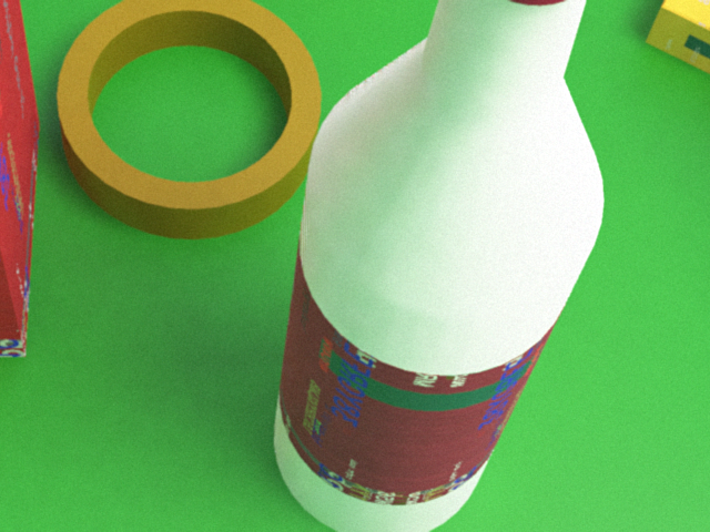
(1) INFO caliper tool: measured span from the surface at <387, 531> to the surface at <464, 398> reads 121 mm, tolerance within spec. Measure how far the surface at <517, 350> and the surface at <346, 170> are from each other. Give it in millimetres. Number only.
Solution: 74
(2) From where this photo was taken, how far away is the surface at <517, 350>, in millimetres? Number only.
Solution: 425
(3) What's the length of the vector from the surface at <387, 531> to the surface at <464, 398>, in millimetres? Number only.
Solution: 121
